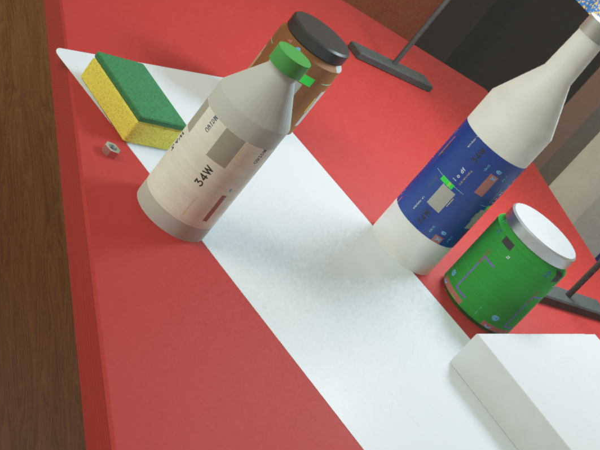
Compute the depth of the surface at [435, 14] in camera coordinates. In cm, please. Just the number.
167.4
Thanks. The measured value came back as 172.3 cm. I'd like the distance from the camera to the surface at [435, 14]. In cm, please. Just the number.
172.3
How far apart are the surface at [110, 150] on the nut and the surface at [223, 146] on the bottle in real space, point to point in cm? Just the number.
11.9
